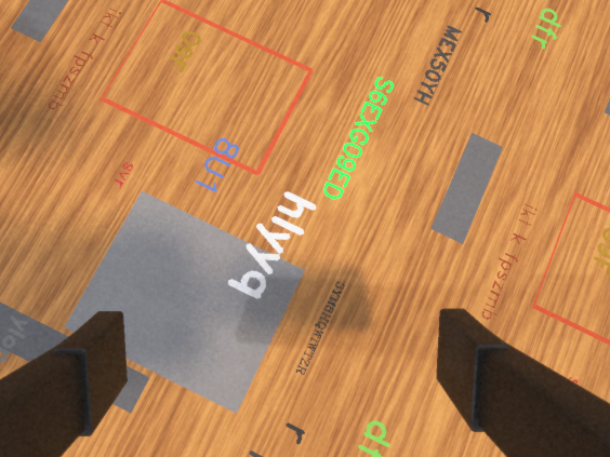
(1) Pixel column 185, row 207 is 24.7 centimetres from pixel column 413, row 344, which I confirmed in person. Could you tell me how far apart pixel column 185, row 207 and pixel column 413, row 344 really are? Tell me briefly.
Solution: The Euclidean distance from pixel column 185, row 207 to pixel column 413, row 344 measures 24.7 centimetres.
